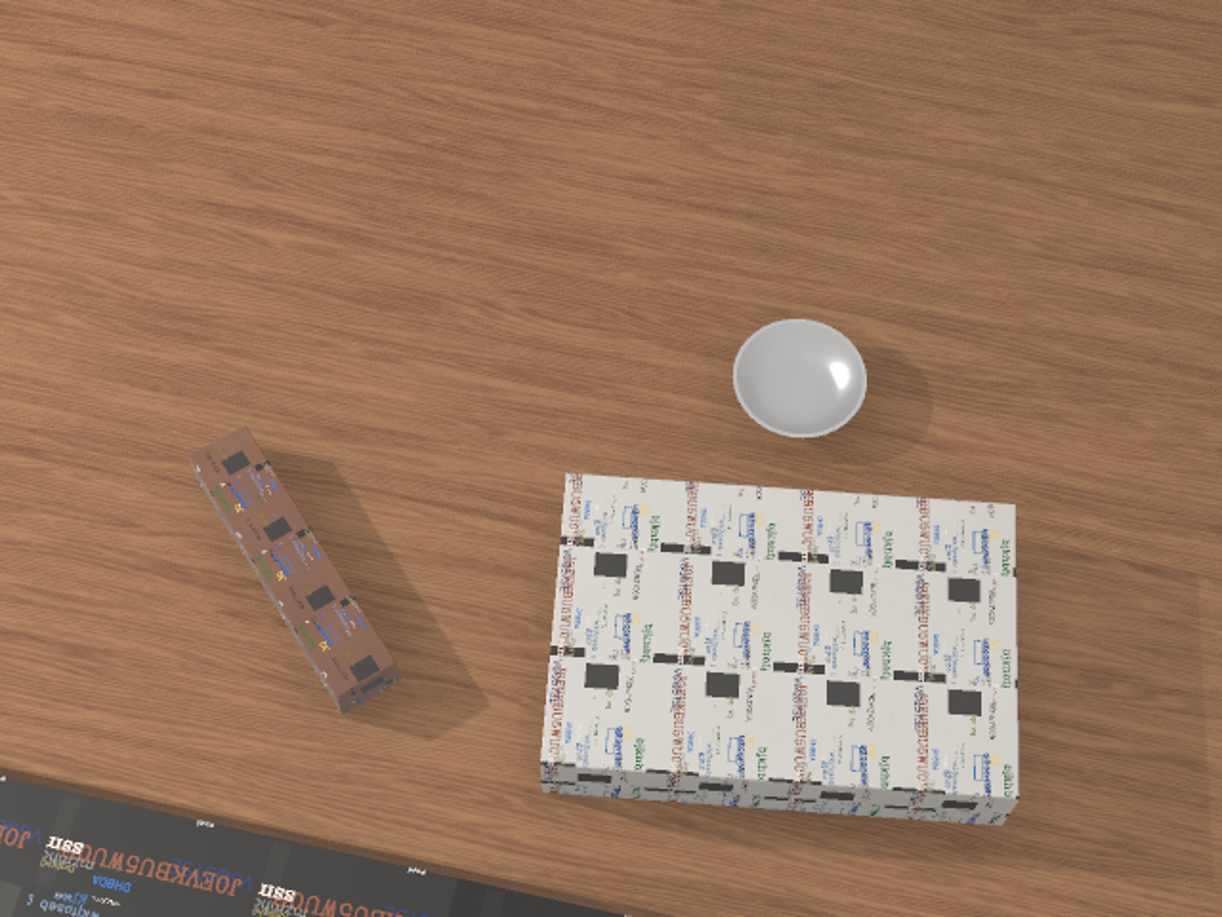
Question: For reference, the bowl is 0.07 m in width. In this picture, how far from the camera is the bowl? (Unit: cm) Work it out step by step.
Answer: Physical span ≈ 7.0 cm, as given
Opposite edges: (734, 378), (865, 378)
Span in the image = 865 − 734 = 131 px
Focal length ≈ 2080 px
Distance = focal length × physical span ÷ span in the image = 2080 × 7.0 ÷ 131 = 111.1 cm
